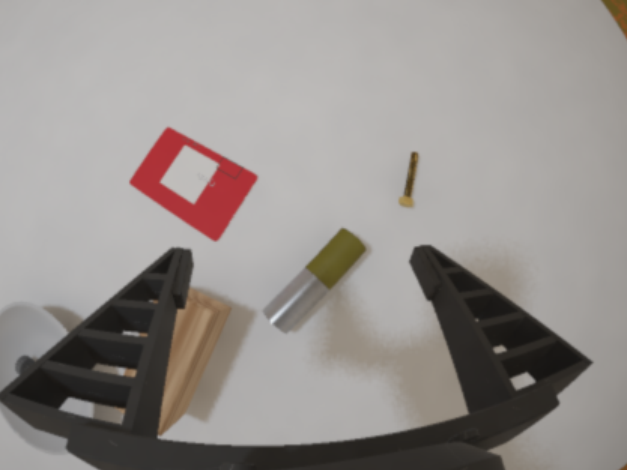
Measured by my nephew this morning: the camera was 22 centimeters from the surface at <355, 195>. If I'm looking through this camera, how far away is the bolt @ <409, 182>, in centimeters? Depth: 21.4 centimeters.
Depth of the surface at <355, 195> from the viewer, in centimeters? You said it's 22 centimeters.
